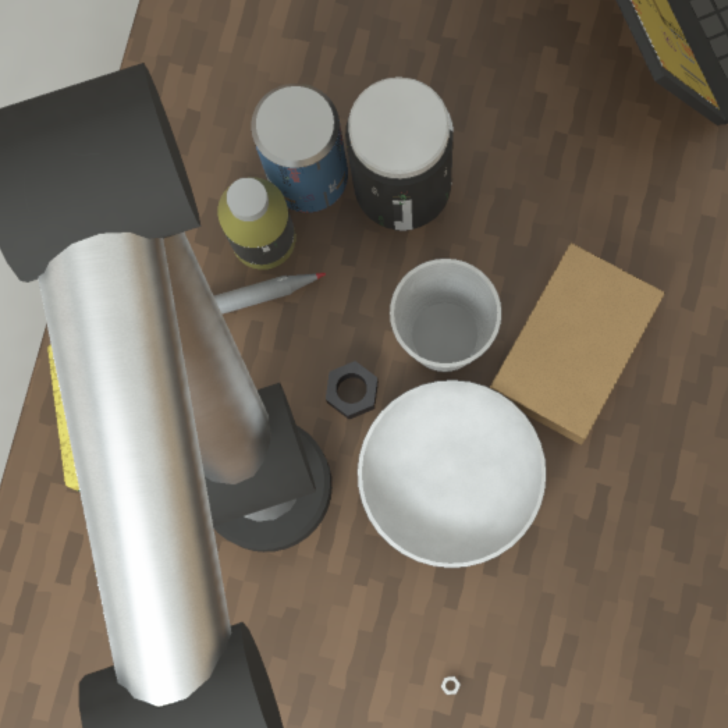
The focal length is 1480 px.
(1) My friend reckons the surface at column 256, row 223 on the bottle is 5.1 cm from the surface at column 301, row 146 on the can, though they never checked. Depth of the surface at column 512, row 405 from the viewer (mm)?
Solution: 1148
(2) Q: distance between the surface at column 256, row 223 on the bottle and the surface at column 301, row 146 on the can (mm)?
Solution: 68
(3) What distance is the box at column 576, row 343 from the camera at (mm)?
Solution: 1160
